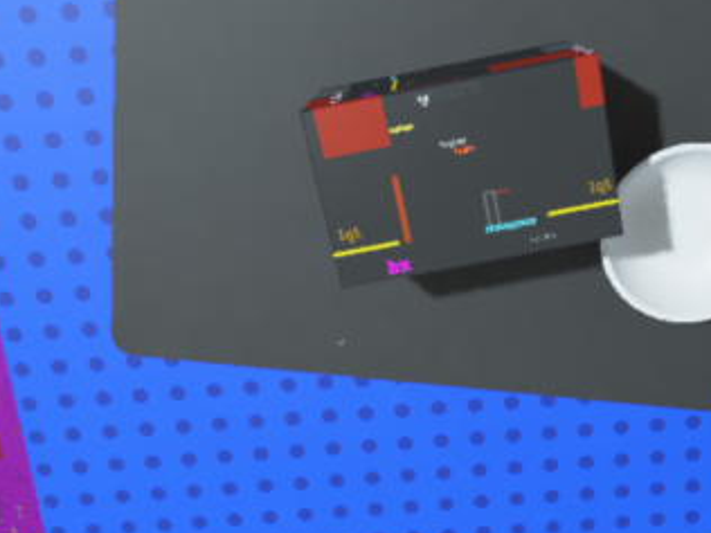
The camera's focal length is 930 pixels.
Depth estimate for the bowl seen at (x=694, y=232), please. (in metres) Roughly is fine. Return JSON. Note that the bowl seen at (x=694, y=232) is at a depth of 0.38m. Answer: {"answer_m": 0.38}
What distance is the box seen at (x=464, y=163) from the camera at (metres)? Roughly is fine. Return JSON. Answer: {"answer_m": 0.31}
